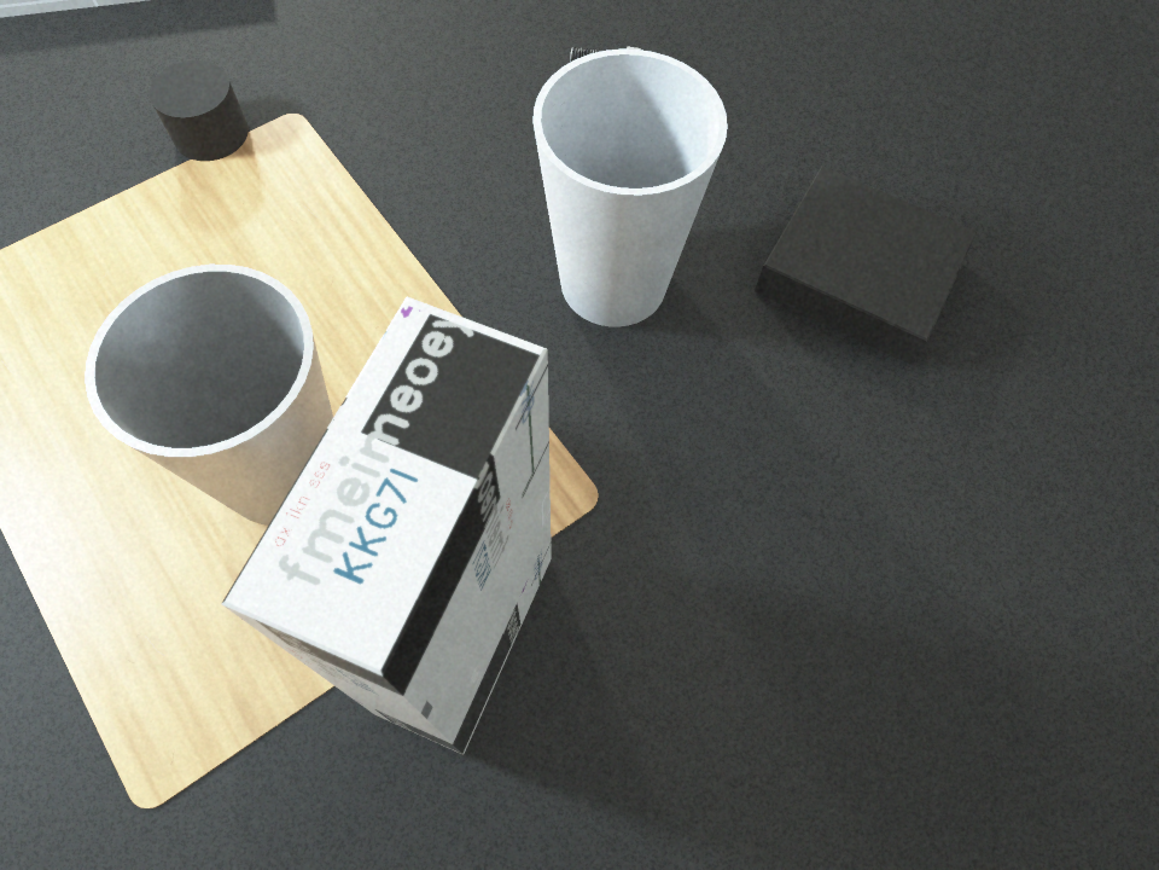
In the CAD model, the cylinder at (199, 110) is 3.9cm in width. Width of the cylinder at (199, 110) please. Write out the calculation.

True span ≈ 3.9 cm (given)
There's nothing to calculate: the width is 3.9 cm.
